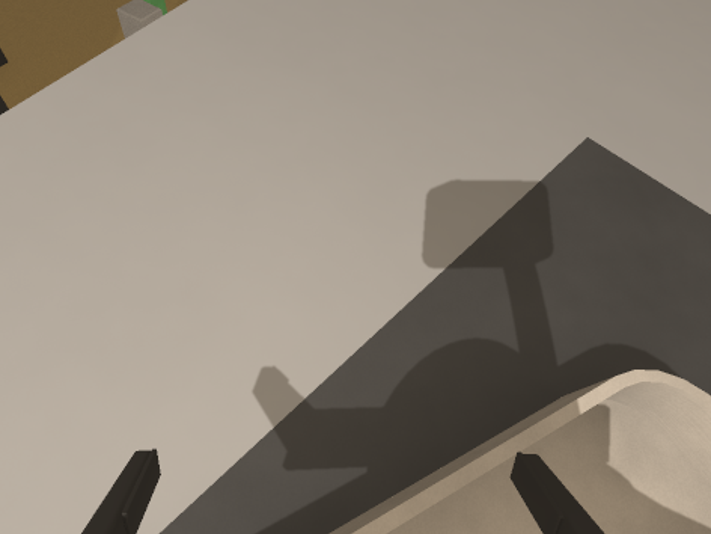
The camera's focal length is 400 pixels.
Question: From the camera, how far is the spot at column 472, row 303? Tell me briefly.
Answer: About 20.5 cm from the camera.

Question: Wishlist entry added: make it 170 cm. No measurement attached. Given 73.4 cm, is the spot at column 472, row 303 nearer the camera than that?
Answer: yes

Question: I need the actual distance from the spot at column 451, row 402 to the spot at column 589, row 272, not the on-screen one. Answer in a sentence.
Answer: They're about 11.4 cm apart.

